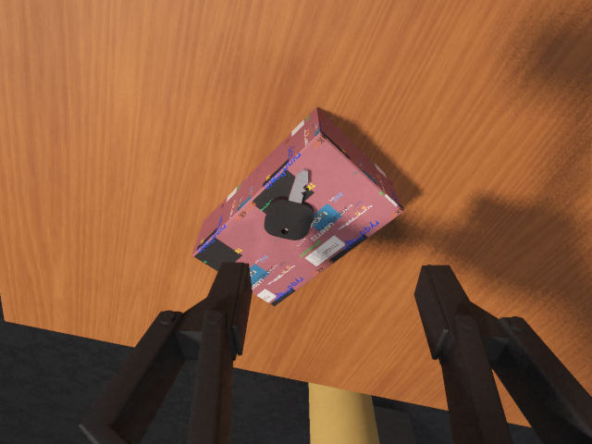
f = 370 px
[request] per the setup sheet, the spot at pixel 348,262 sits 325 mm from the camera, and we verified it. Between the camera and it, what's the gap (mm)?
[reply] 325 mm.
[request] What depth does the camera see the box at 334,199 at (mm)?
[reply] 233 mm.
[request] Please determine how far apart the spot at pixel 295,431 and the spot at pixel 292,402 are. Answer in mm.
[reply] 329 mm.
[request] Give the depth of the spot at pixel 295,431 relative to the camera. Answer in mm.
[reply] 2180 mm.
